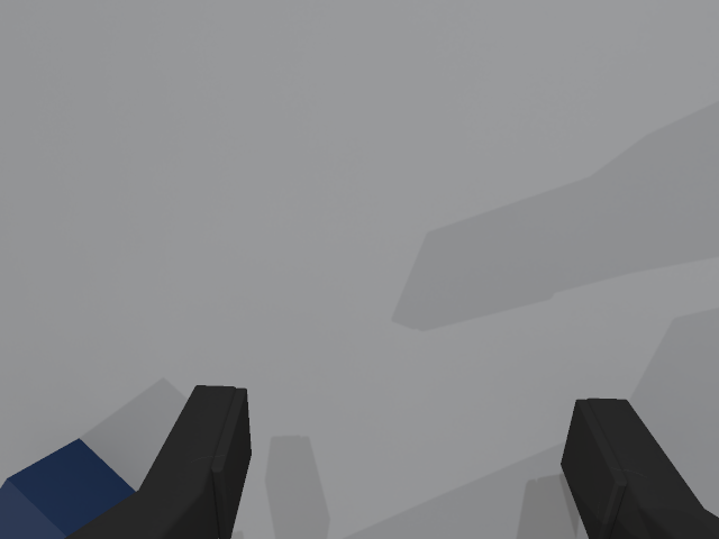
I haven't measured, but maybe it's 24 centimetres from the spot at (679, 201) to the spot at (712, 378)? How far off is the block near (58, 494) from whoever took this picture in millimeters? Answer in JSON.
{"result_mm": 143}
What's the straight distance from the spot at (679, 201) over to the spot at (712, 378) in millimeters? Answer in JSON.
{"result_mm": 36}
